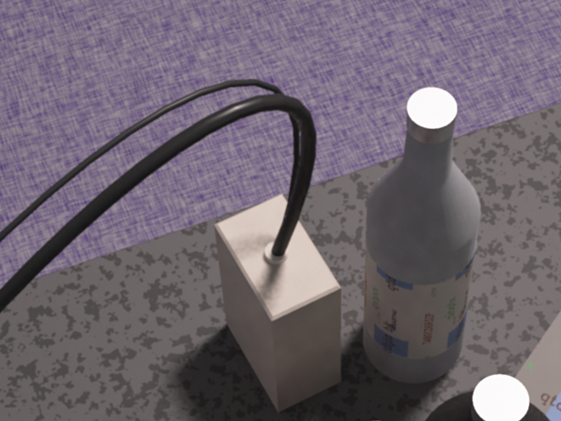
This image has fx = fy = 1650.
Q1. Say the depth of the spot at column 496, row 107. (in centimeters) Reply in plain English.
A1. The camera is separated from the spot at column 496, row 107 by 235.2 cm.

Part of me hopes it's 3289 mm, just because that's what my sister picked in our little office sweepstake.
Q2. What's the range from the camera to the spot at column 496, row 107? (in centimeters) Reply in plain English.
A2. The range from the camera to the spot at column 496, row 107 is 235.2 cm.

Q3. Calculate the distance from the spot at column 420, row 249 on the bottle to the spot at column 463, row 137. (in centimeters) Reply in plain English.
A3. A string stretched from the spot at column 420, row 249 on the bottle to the spot at column 463, row 137 would measure 29.6 cm.

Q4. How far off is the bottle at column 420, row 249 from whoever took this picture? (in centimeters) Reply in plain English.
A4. The scene depth at the bottle at column 420, row 249 is 107.2 cm.

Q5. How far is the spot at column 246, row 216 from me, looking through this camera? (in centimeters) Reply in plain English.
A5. Seen from the camera, the spot at column 246, row 216 lies at a depth of 114.3 cm.

